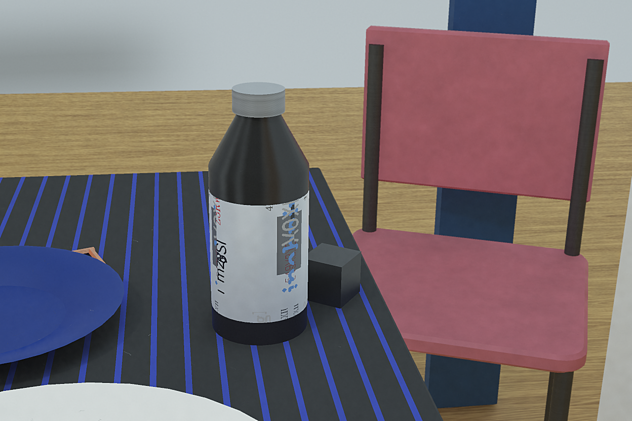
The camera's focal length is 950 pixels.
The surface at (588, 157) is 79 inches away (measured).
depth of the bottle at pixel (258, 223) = 25.3 inches
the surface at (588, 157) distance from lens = 79 inches
